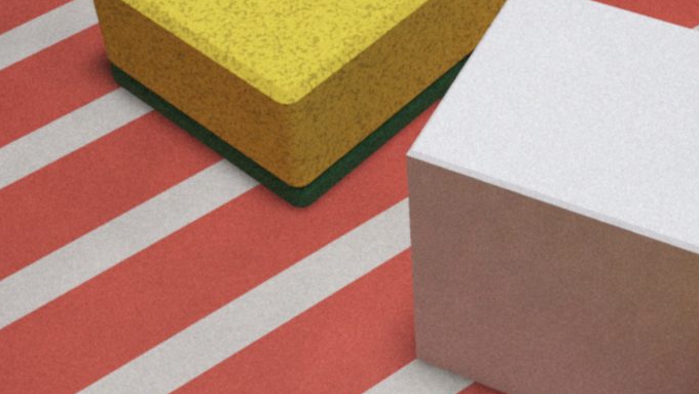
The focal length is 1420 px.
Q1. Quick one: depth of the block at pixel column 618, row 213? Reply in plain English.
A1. About 22.8 cm.

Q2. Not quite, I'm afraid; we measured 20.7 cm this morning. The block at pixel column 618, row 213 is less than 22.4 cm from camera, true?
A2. yes

